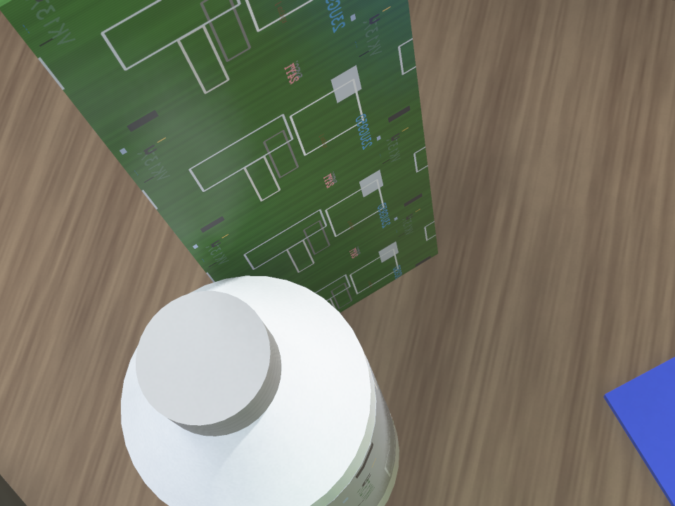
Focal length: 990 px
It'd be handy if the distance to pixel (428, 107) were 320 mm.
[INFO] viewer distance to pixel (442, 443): 332 mm.
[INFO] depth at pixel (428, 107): 377 mm.
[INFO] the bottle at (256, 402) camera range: 213 mm.
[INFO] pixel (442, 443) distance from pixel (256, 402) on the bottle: 133 mm.
